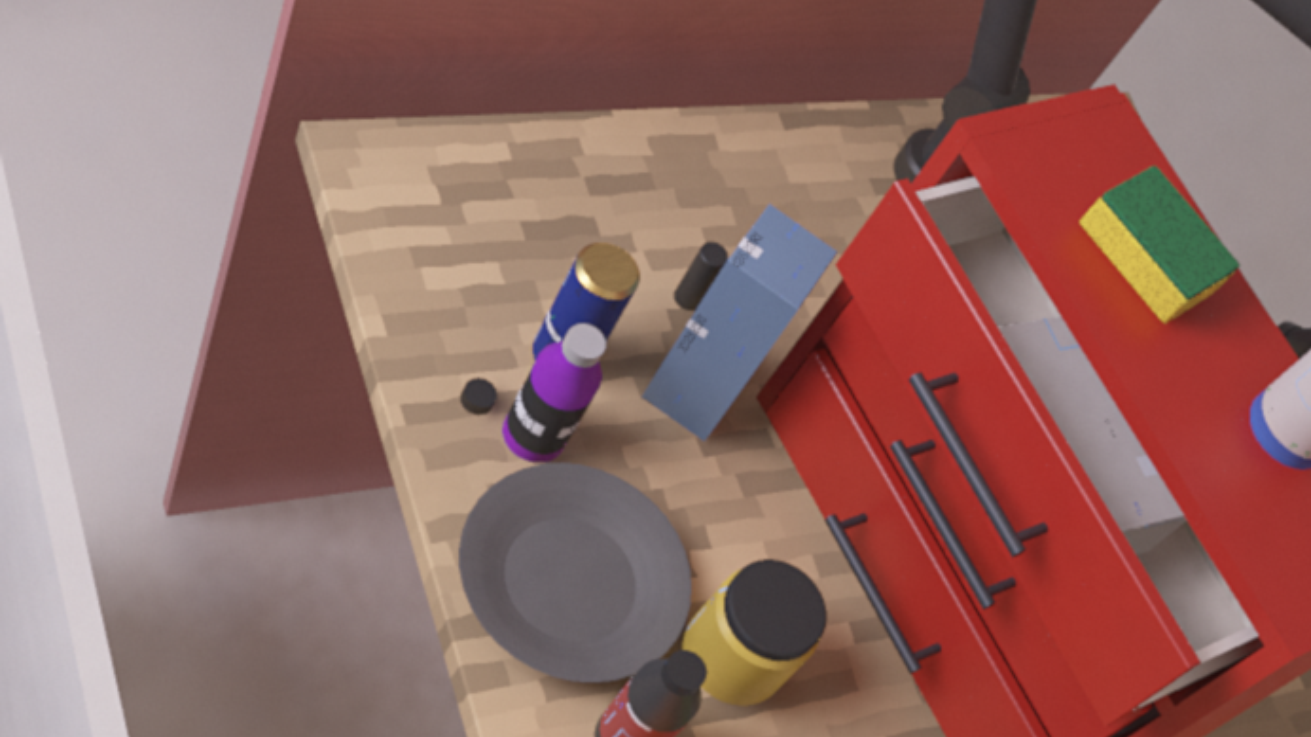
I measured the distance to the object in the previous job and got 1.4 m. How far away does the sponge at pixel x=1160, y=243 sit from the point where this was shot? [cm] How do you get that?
Physical size ≈ 6.8 cm
Edges: (1122, 273), (1194, 212)
Size in pixels = sqrt((1194 - 1122)^2 + (273 - 212)^2) = 94 px
Focal length ≈ 1870 px
Depth = focal length * physical size / size in pixels = 1870 * 6.8 / 94 = 135.3 cm
